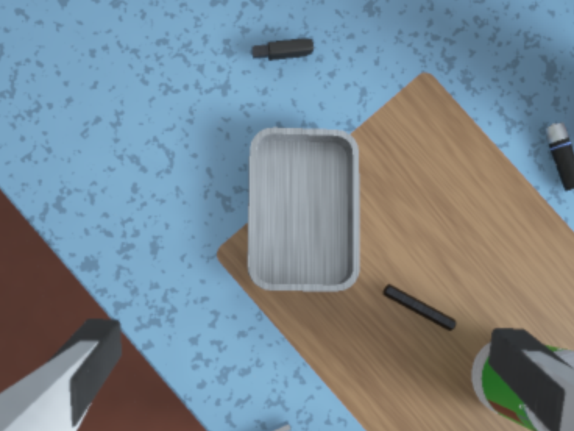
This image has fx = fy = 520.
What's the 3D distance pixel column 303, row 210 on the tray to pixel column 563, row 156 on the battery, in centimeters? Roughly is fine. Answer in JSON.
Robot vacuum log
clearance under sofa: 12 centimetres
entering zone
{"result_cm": 20}
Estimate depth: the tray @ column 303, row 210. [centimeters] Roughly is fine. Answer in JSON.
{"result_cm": 38}
